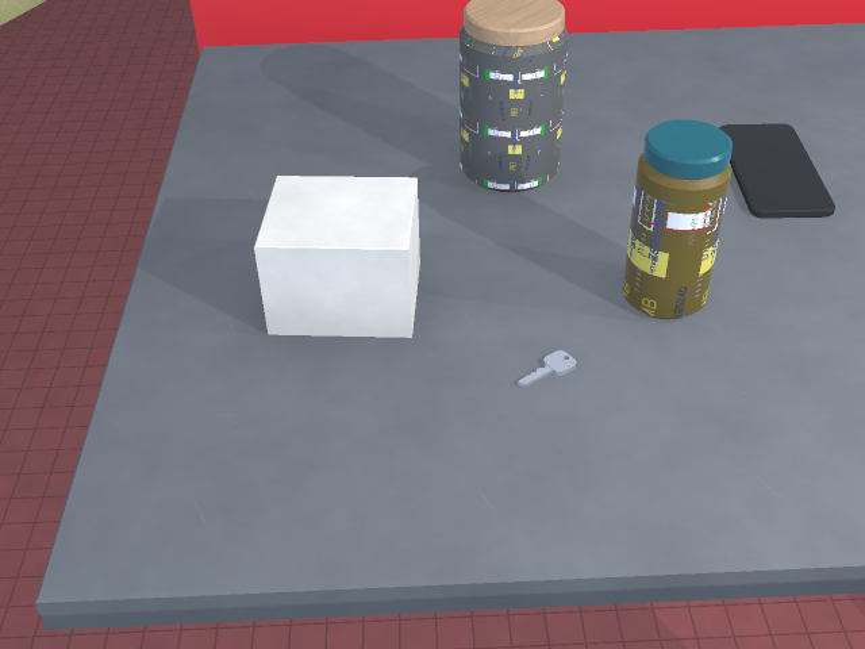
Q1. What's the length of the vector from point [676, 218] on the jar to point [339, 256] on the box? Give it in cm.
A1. Around 22 cm.

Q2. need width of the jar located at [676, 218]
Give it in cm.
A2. Around 6 cm across.

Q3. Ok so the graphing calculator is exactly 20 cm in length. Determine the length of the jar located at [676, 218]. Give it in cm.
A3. I'd put the jar located at [676, 218] at 14 cm.

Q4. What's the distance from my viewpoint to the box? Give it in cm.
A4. About 69 cm from the camera.

